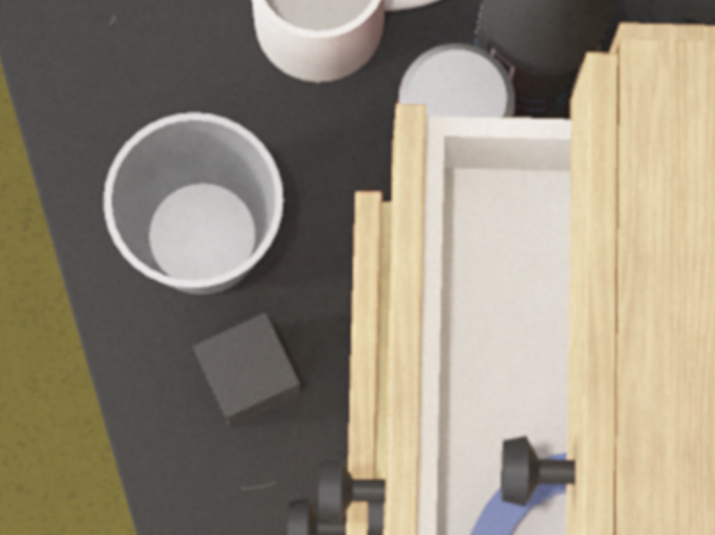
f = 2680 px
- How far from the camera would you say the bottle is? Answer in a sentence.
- The bottle has a depth from the camera of 119.6 cm.
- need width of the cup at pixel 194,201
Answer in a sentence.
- In reality, the cup at pixel 194,201 is 8.7 cm wide.
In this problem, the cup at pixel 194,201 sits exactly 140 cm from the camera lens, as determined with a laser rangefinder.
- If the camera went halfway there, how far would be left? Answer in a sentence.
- Going by the figure you gave, it's 70 cm.
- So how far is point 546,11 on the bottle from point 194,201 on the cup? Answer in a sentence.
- The distance from point 546,11 on the bottle to point 194,201 on the cup is 25.1 cm.
